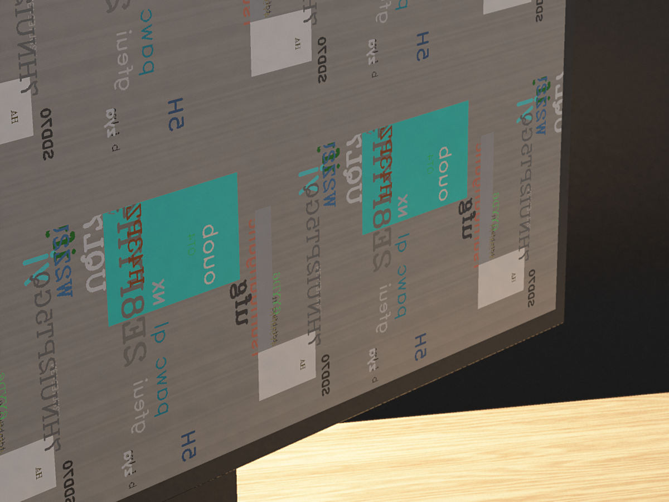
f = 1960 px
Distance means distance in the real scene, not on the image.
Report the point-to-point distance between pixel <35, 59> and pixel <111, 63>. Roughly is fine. ~4cm
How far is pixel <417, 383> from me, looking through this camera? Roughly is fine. Around 106cm.
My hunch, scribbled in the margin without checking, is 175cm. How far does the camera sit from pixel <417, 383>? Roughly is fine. About 106cm from the camera.
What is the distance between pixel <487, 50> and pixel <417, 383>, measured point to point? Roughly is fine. About 18cm.
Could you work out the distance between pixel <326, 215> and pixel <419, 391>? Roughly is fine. Looks like 64cm.
